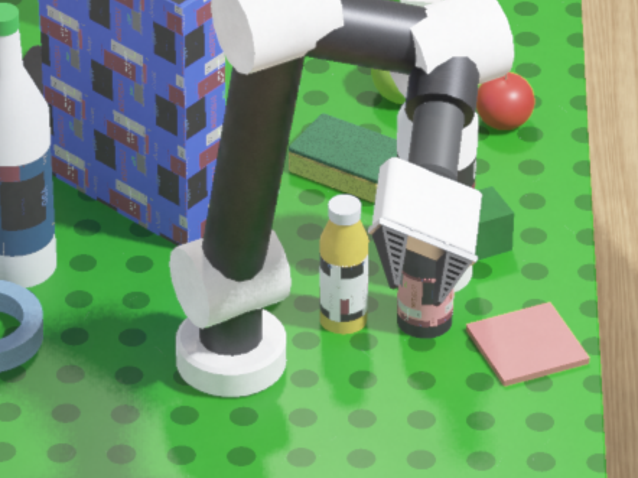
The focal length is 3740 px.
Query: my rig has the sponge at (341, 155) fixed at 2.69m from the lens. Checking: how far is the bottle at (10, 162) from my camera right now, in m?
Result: 2.54m.
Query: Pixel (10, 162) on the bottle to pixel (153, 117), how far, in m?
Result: 0.11m.
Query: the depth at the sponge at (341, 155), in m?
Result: 2.69m.
